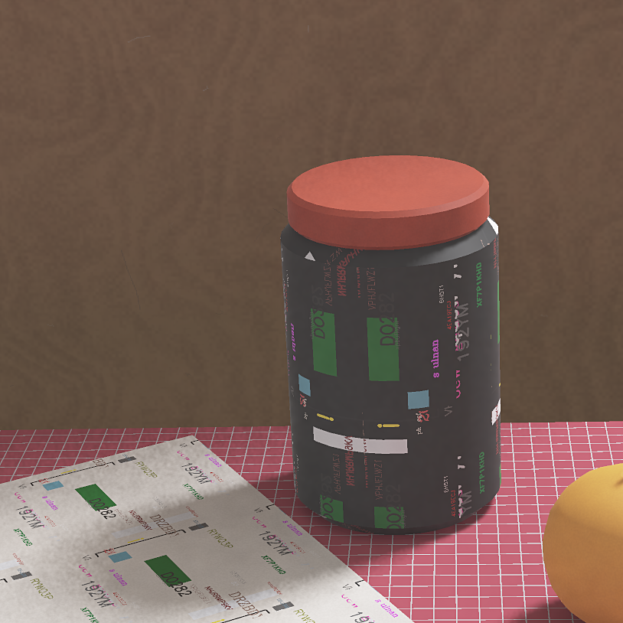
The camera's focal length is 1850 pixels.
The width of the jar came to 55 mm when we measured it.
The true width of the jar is 55 mm.
